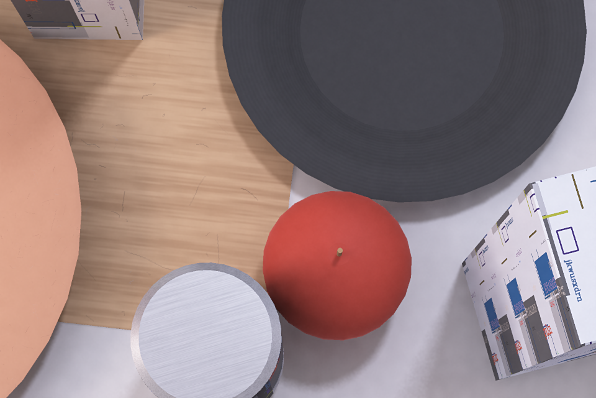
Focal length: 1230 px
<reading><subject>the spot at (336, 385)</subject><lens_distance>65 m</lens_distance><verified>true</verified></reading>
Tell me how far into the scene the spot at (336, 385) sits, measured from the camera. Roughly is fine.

That 65 m doesn't fit this picture. I'd estimate 65 cm.

